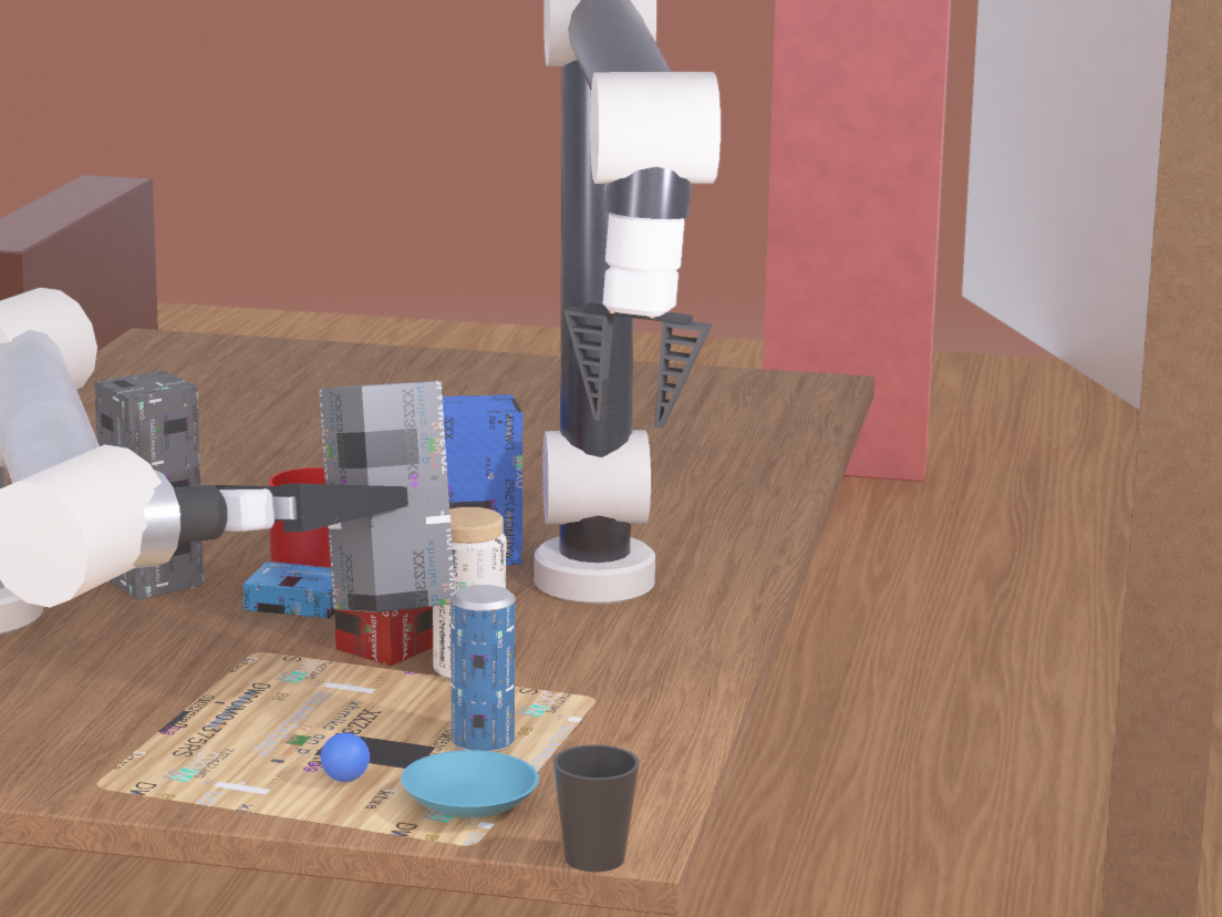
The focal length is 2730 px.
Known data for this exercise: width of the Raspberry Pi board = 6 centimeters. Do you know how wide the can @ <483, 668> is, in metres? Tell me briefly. 0.05 m or so.
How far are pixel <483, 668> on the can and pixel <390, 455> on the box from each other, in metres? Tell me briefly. Close to 0.2 m.
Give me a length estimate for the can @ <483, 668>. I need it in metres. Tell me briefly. Probably 0.14 m.
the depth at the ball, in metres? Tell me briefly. 2.2 m.
